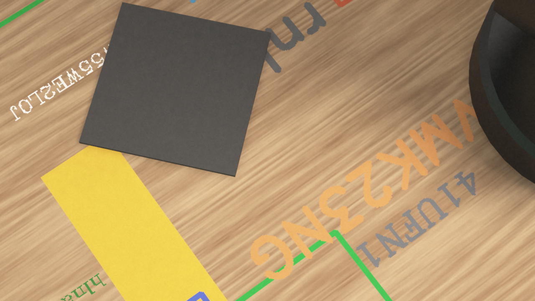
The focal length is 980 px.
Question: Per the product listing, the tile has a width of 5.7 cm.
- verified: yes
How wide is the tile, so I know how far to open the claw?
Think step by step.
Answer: Physical span ≈ 5.7 cm (your figure)
Answer: 5.7 cm
